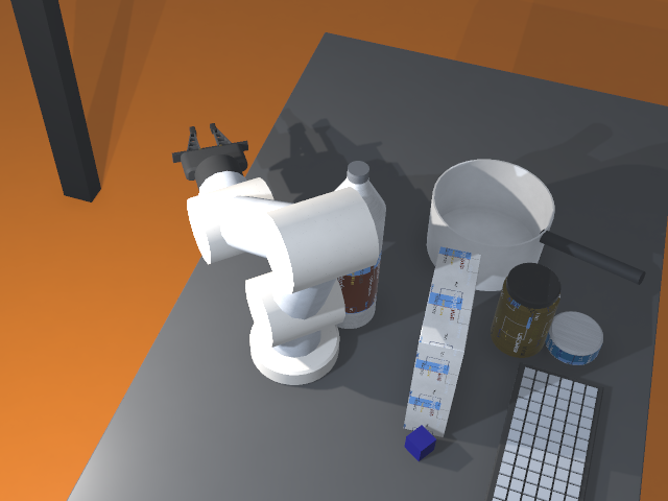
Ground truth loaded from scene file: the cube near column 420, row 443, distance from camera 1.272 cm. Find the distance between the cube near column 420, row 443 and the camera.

It looks closer to 1.272 m, so I'd double-check that 1.272 cm.

